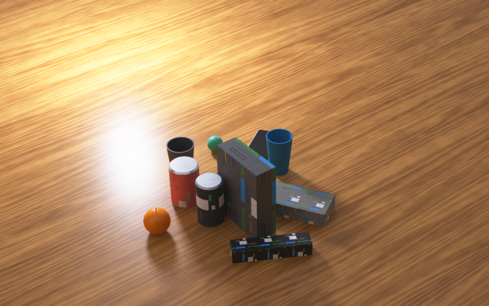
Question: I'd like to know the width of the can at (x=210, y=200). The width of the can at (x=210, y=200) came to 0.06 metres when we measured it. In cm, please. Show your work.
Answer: Real size = 6.0 cm (your figure)
So the width is 6.0 cm.
